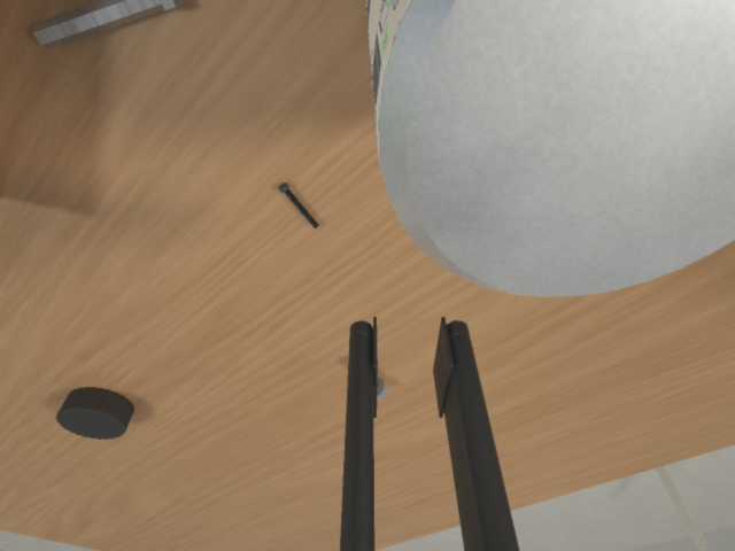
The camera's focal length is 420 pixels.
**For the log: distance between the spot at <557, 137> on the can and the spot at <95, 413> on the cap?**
13 in

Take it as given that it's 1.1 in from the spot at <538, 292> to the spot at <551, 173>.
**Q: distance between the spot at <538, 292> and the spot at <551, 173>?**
1.1 in

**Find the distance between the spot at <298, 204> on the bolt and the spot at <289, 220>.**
0.5 in

